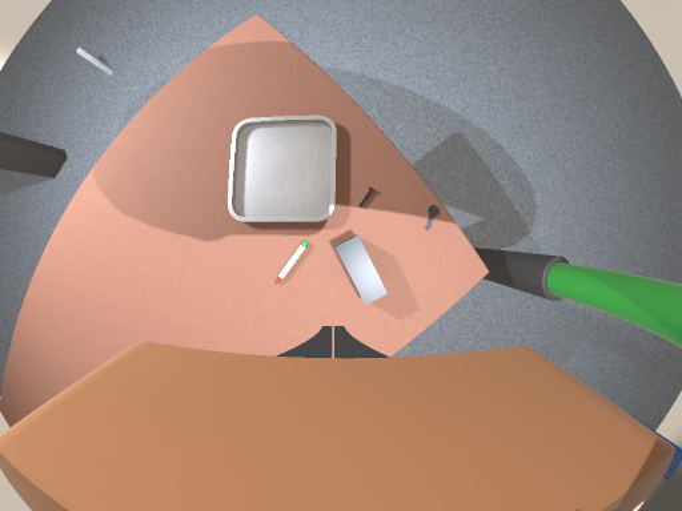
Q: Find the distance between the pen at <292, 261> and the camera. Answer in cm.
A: ~44.3 cm
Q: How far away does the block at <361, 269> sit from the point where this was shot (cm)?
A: ~40.9 cm
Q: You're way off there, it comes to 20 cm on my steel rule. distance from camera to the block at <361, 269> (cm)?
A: 20 cm
